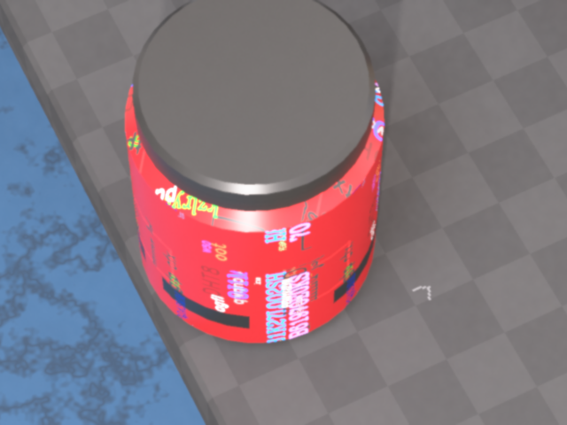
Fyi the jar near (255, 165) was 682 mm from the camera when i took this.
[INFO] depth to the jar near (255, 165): 682 mm.
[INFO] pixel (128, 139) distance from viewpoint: 709 mm.
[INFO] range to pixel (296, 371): 767 mm.
